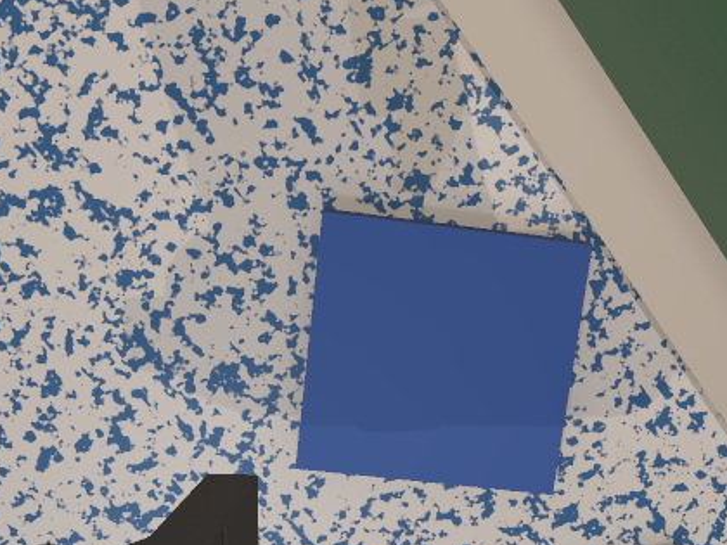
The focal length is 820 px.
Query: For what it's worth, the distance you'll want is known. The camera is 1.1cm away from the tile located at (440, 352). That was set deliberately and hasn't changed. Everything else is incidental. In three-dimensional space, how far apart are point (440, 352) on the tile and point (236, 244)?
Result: about 6cm
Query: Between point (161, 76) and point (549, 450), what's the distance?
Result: about 14cm
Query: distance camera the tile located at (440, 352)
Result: I think there's been a mix-up: it looks like 22cm, not 1.1cm.
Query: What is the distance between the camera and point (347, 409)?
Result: about 23cm
